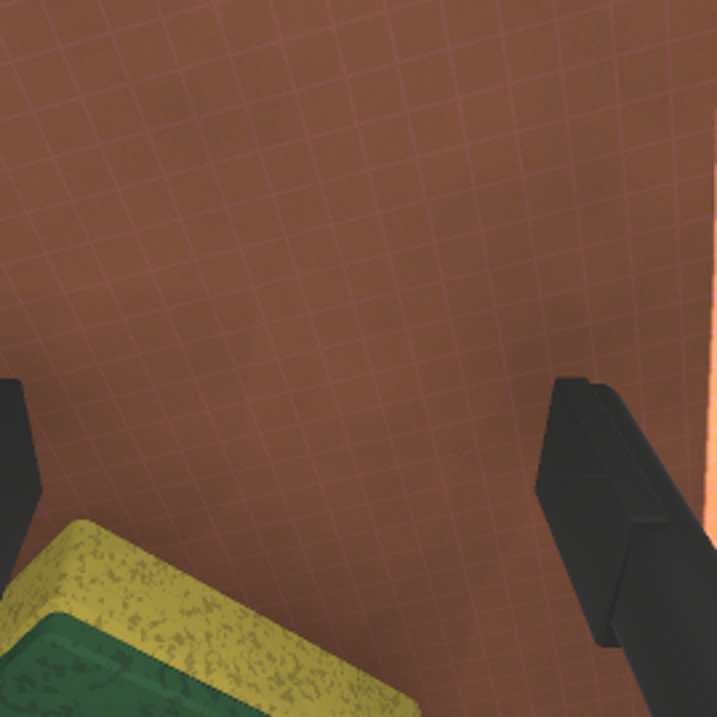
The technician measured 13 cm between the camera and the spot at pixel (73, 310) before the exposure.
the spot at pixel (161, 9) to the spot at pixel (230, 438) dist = 8.5 cm
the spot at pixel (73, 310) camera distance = 13 cm
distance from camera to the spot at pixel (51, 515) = 15.9 cm
